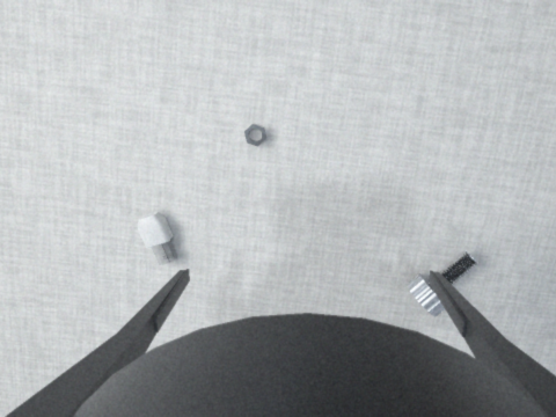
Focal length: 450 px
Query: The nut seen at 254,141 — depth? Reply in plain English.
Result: 29.1 cm from the camera.
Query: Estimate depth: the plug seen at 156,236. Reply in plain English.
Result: The depth is 30.3 cm.
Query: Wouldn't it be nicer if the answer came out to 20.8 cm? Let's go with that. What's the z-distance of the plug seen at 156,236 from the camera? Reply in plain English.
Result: Around 30.3 cm.
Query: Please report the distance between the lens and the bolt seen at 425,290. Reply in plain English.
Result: 29.6 cm, roughly.
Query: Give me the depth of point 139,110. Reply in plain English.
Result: The camera is 29.4 cm from point 139,110.
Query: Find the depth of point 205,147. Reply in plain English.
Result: Point 205,147 sits about 29.9 cm away.
